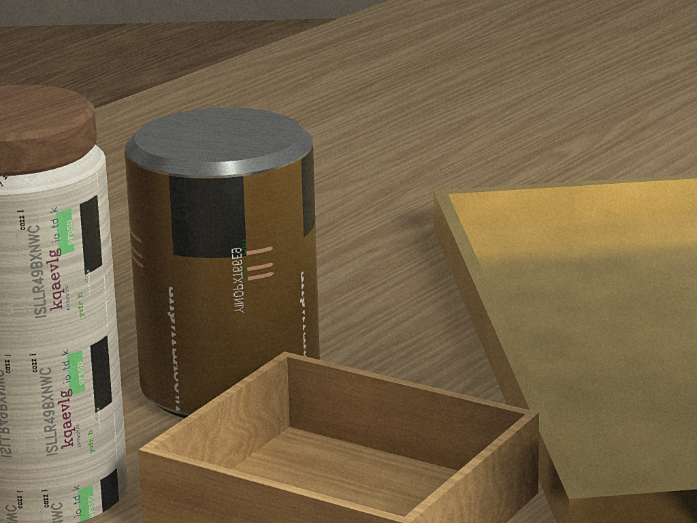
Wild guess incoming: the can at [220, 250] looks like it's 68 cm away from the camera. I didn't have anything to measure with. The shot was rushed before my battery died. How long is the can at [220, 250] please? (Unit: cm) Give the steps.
Distance from the camera ≈ 87.1 cm
Edge pixels: (216, 107), (234, 384)
Size in pixels = √((234 - 216)² + (384 - 107)²) = 278 px
Focal length ≈ 2190 px
Physical size = distance from the camera × size in pixels / focal length = 87.1 × 278 / 2190 = 11.1 cm
